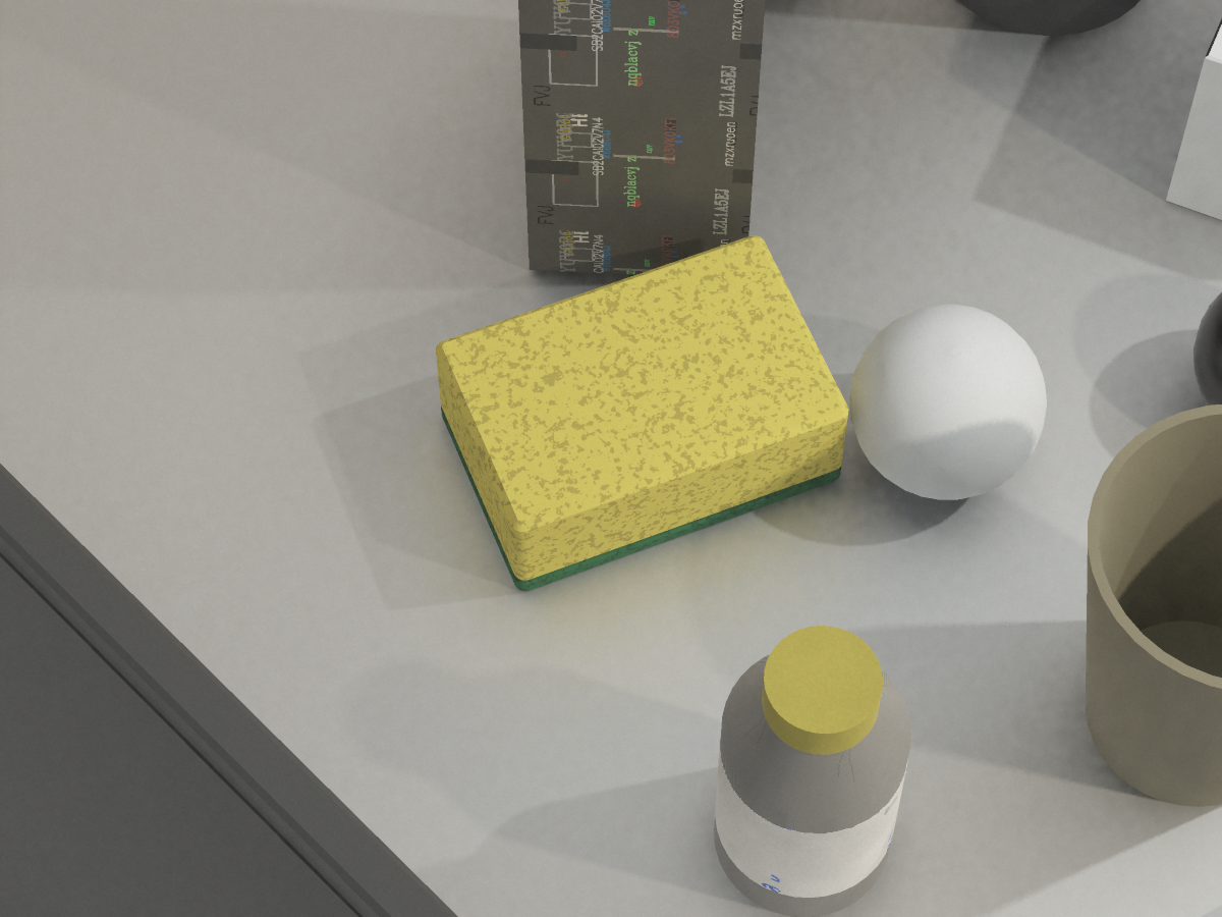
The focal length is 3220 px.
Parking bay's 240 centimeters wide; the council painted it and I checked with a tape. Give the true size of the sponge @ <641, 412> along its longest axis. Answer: 10.8 centimeters
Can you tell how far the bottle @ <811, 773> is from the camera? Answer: 82 centimeters
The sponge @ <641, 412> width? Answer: 7.6 centimeters
